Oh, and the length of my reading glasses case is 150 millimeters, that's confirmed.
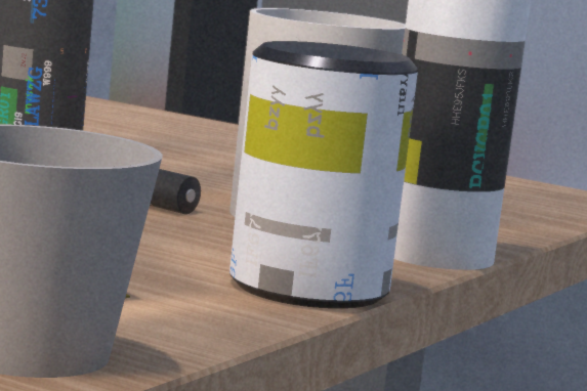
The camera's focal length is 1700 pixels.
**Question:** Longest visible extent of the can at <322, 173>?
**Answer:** roughly 119 millimeters

